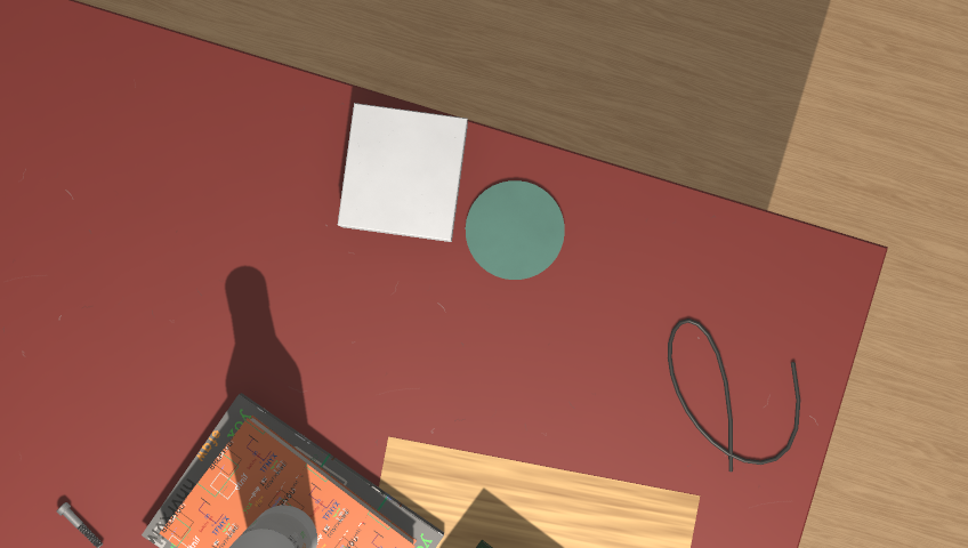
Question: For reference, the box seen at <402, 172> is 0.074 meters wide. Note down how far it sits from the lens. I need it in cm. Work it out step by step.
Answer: Real size = 7.4 cm (from the question)
Edges: (346, 164), (459, 180)
Size in pixels = √((459 - 346)² + (180 - 164)²) = 114 px
Focal length ≈ 1310 px
Depth = focal length × real size / size in pixels = 1310 × 7.4 / 114 = 85.0 cm
